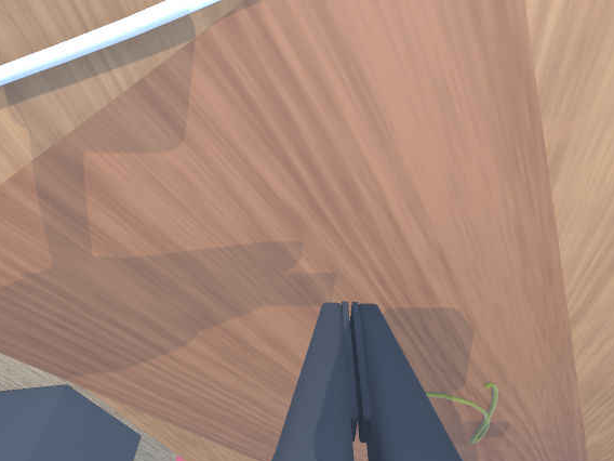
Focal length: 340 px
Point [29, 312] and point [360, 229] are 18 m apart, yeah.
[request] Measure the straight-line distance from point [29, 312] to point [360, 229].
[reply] About 17.6 centimetres, going by the photo. Is 18 m a typo?
